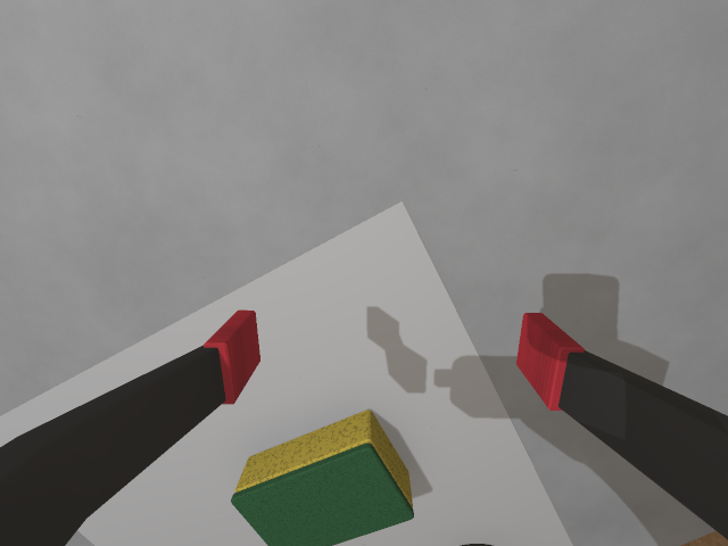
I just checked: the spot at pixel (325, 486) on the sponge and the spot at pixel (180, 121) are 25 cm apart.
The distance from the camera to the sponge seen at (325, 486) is 23 cm.
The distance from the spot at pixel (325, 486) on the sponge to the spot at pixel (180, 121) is 25 cm.
